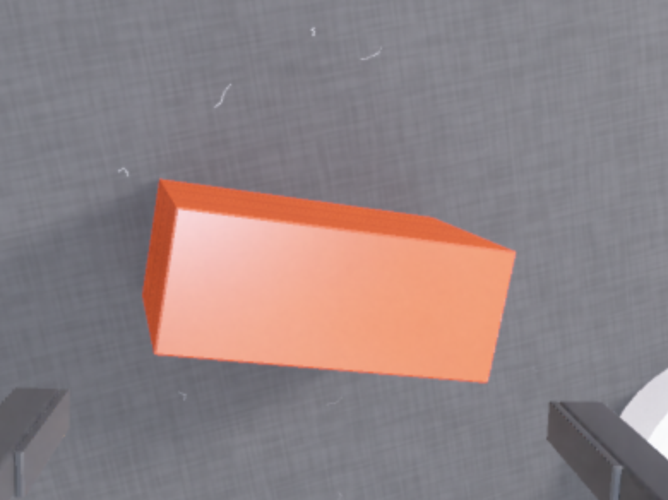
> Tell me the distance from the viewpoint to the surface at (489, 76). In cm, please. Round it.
26 cm.
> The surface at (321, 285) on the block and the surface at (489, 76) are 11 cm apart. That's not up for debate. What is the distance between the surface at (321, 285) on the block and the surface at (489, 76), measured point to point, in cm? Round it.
11 cm.
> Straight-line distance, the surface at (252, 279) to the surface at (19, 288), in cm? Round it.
9 cm.
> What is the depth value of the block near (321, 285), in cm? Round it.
20 cm.
